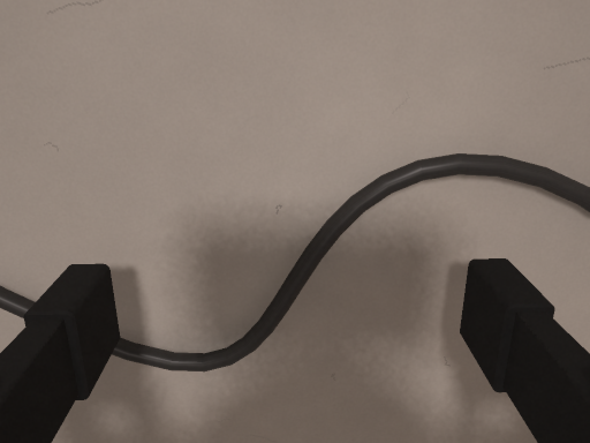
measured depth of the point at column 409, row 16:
115mm
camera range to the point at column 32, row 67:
120mm
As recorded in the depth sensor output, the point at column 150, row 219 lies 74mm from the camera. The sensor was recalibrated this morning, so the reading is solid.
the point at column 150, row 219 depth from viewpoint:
74mm
